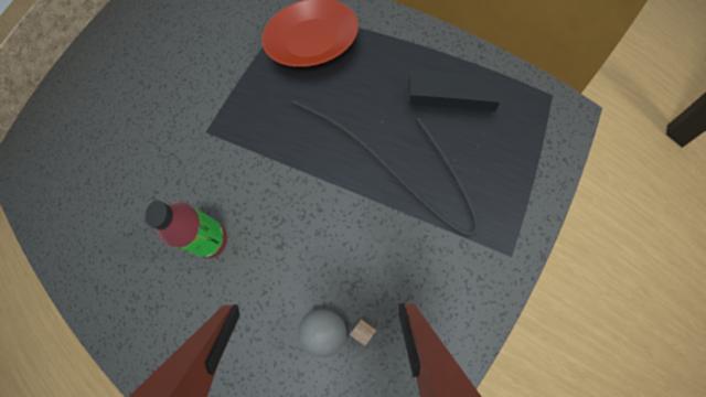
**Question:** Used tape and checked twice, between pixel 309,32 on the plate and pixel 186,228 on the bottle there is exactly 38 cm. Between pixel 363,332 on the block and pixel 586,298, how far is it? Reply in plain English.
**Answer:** It comes to 91.5 cm.

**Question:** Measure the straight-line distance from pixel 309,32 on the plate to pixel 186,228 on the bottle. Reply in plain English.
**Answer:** Using the given value, 38 cm.

